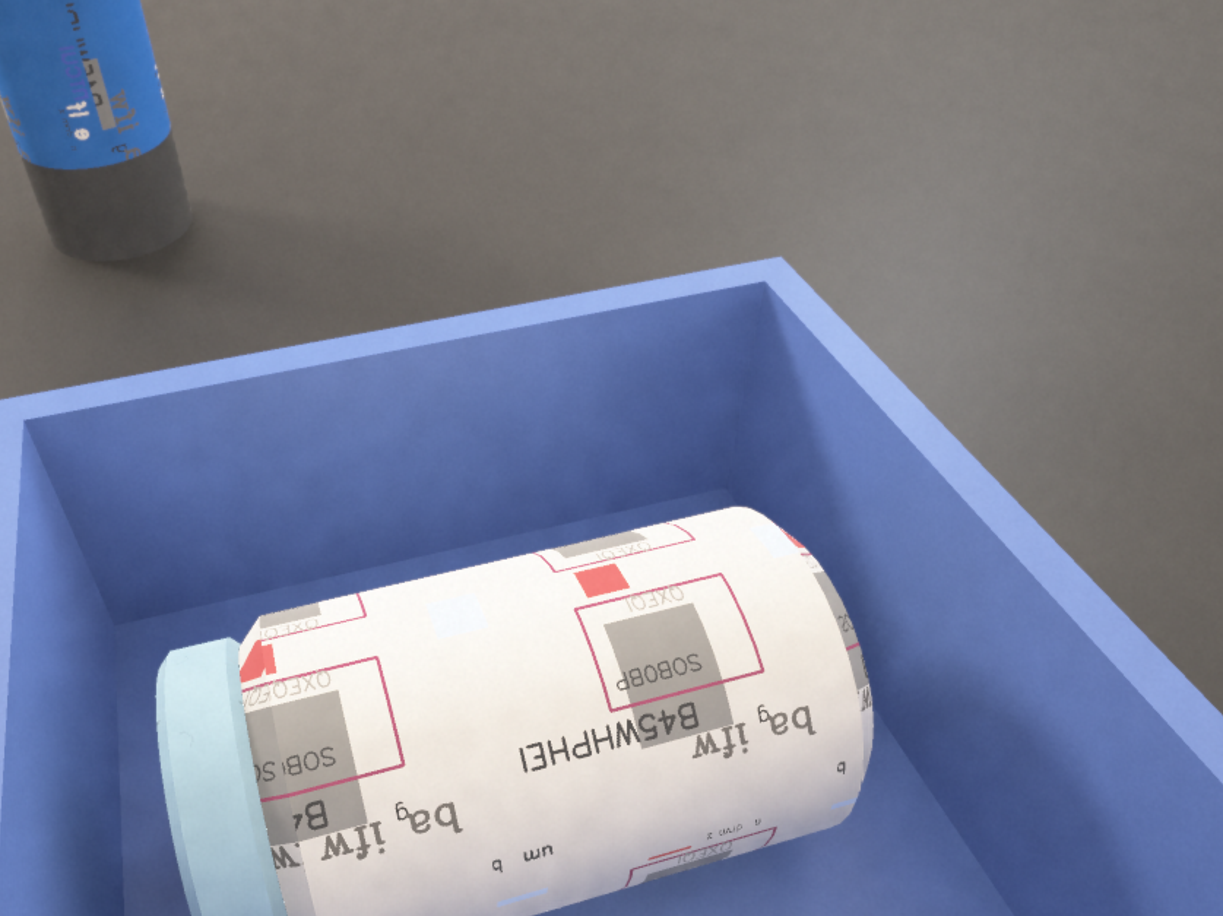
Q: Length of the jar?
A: I make the jar about 125 mm.
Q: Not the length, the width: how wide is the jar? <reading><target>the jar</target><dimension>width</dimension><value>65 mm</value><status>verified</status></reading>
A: 65 mm wide.
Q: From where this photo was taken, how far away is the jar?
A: The camera is 176 mm from the jar.
